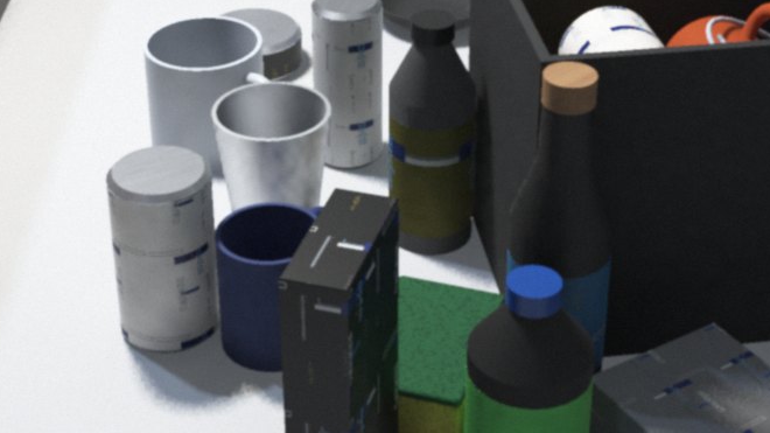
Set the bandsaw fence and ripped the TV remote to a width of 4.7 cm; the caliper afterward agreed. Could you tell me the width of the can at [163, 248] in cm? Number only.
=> 6.4
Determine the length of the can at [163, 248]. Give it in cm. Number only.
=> 13.3
